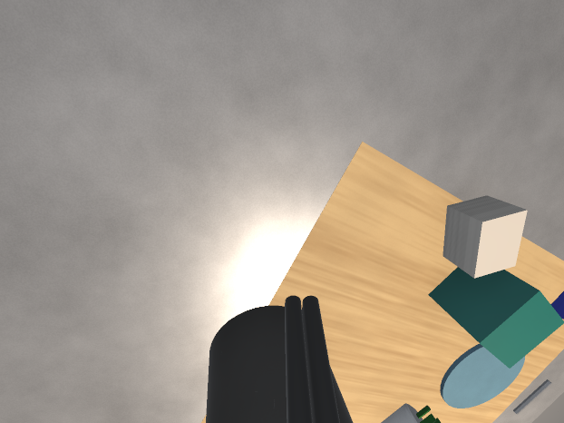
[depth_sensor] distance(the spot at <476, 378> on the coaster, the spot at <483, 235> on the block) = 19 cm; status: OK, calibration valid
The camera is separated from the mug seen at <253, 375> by 14 cm.
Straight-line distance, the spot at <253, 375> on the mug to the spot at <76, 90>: 16 cm.
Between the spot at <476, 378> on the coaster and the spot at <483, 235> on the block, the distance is 19 cm.
